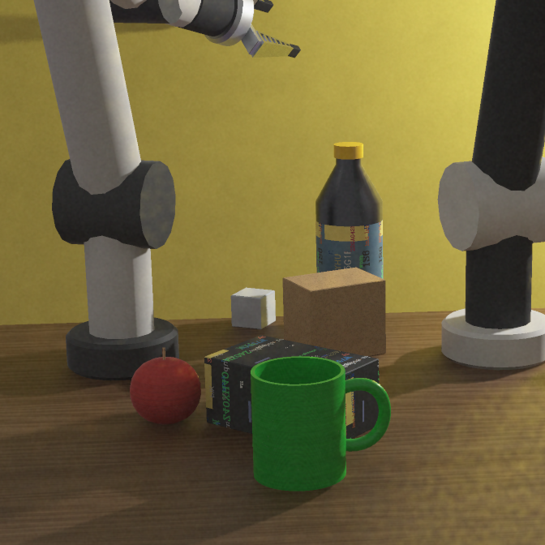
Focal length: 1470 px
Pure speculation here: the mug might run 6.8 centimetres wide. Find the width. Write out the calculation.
Depth: about 113.0 cm
Edges: (252, 425), (389, 420)
Span in the image = sqrt((389 - 252)^2 + (425 - 420)^2) = 137 px
Physical span = depth * span in the image / focal length = 113.0 * 137 / 1470 = 10.5 cm
